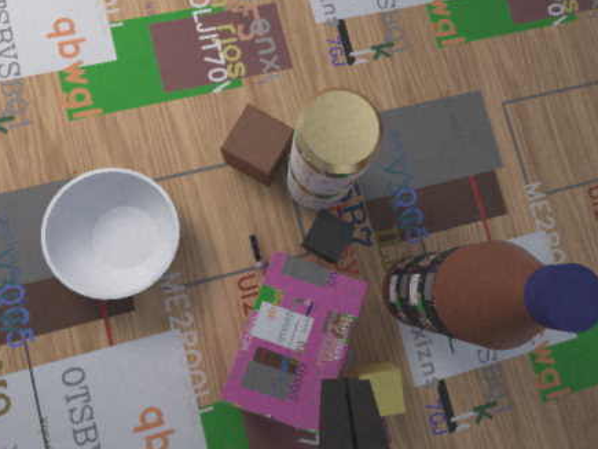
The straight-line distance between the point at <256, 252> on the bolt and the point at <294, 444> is 16 cm.
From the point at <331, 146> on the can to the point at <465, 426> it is 28 cm.
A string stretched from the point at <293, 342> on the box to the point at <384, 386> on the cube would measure 8 cm.
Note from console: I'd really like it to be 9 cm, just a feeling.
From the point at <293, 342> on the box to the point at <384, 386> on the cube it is 8 cm.
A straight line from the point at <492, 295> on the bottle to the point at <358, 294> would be 13 cm long.
